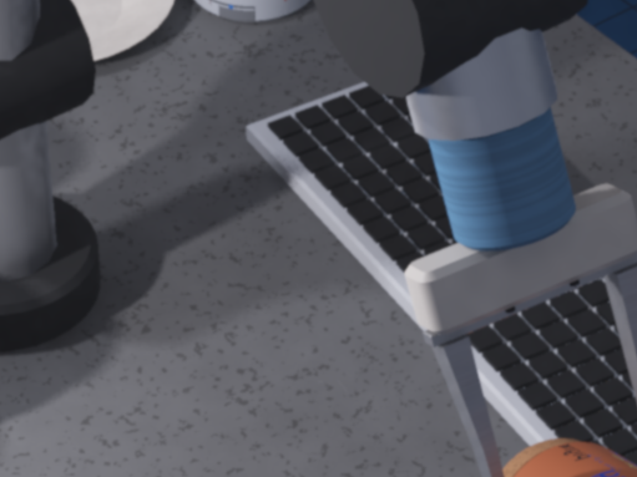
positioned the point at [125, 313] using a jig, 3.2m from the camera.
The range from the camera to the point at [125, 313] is 3.2m.
